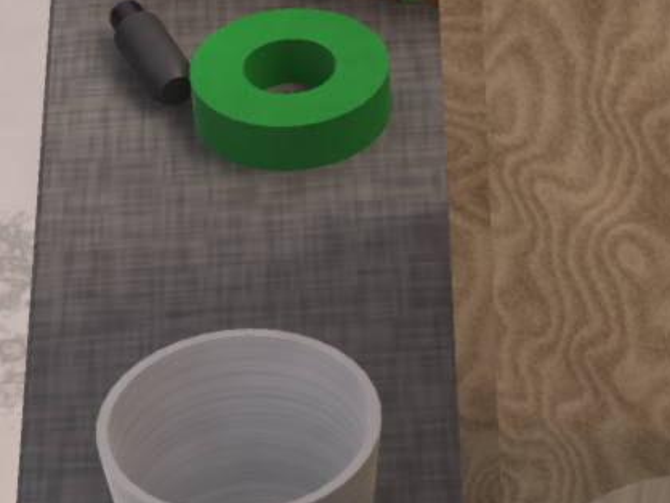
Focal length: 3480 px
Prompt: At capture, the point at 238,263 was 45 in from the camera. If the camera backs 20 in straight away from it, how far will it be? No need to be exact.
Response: 65 in

